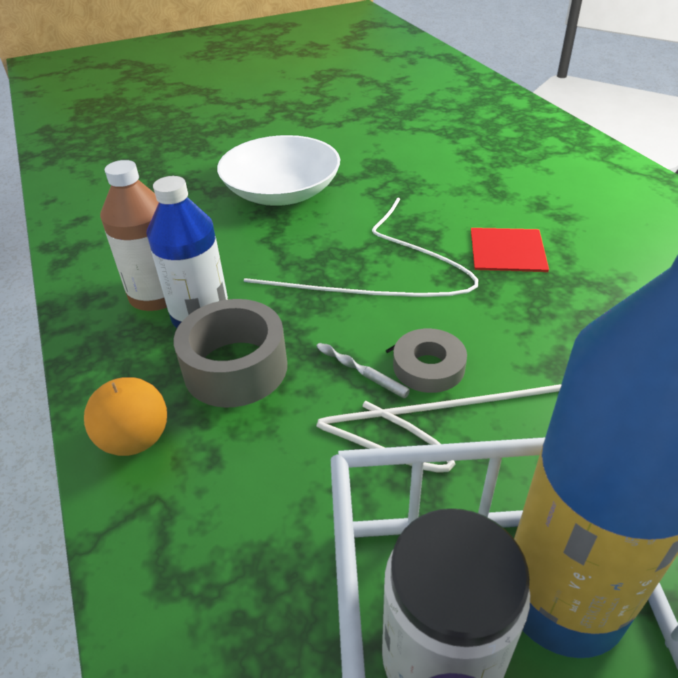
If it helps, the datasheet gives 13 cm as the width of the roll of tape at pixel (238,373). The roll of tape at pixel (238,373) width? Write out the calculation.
Physical size = 13.0 cm, as given
There's nothing to calculate: the width is 13.0 cm.
